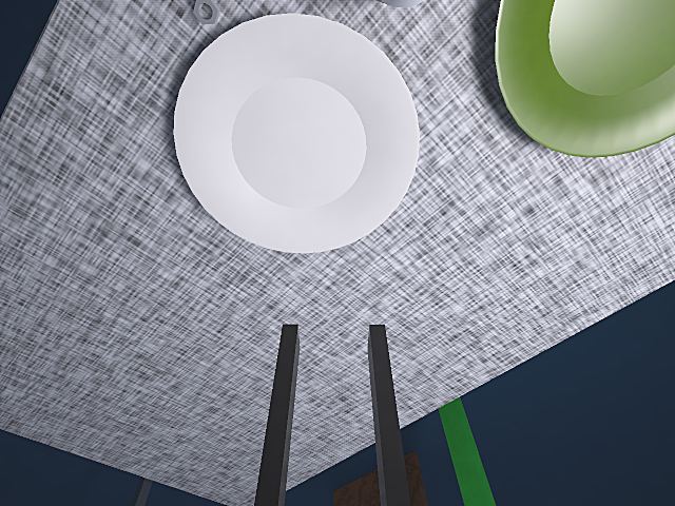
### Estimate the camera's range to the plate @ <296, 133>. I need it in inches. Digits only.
13.4

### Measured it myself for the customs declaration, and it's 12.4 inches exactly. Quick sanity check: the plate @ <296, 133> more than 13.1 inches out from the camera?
No.

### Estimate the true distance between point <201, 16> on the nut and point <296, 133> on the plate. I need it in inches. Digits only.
4

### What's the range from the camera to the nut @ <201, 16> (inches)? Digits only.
10.4

